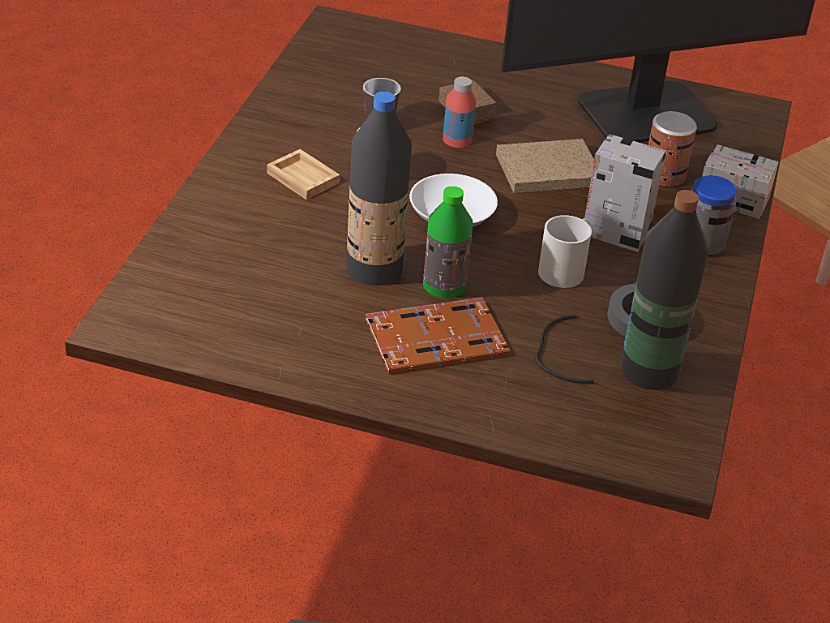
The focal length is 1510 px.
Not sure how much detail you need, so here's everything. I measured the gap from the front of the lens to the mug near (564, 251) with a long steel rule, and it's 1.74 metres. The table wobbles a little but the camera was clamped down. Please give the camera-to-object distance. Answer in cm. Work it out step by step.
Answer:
Depth = 174.0 cm (given)
No estimate is needed, so the answer is 174.0 cm.
